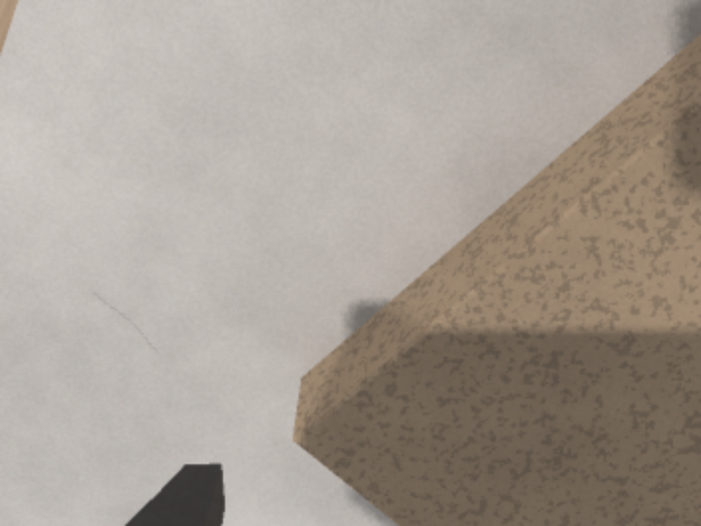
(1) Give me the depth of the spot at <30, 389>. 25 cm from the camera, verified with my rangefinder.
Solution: 25 cm.
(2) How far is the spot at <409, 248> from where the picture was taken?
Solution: The camera is 22.6 cm from the spot at <409, 248>.
